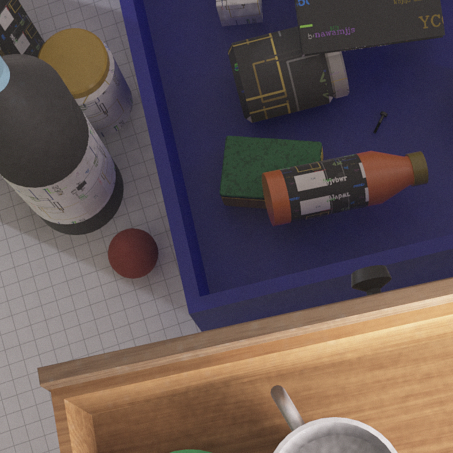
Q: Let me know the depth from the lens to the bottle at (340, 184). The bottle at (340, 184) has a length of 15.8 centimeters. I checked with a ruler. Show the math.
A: True size ≈ 15.8 cm (your figure)
Opposite edges: (265, 200), (426, 166)
Apparent size = √((426 − 265)² + (200 − 166)²) = 165 px
Focal length ≈ 1310 px
Distance from the camera = focal length × true size / apparent size = 1310 × 15.8 / 165 = 125.4 cm
